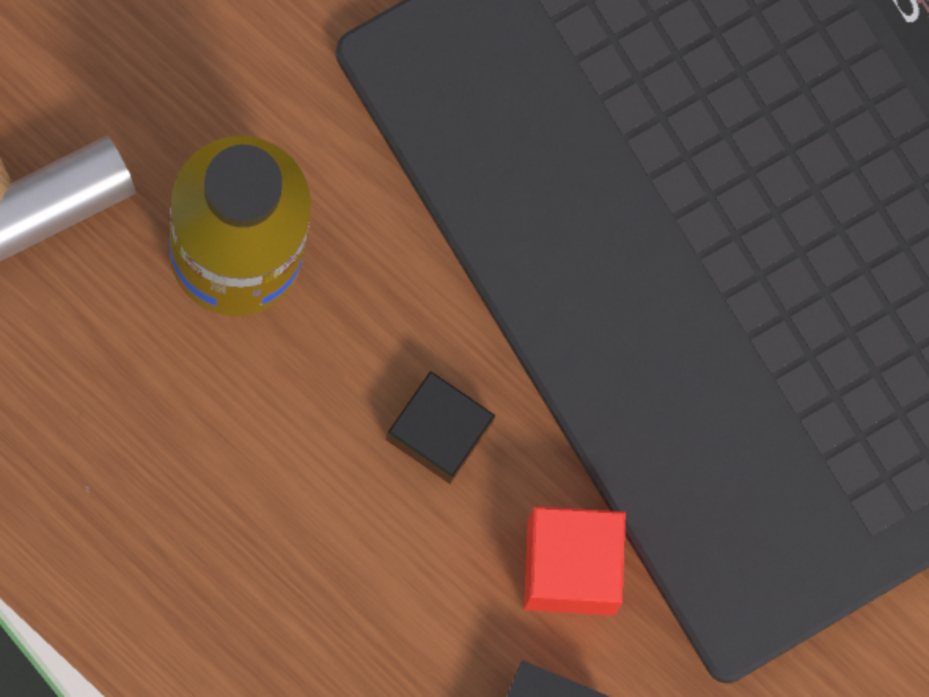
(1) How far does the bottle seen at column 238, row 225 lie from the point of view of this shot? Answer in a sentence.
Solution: The distance between the lens and the bottle seen at column 238, row 225 is 207 centimeters.
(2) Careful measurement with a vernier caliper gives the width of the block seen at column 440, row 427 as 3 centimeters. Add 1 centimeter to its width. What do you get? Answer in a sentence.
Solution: It works out to 4 centimeters.
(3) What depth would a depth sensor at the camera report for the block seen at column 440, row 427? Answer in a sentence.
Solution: In camera coordinates, the block seen at column 440, row 427 has a depth of 202 centimeters.
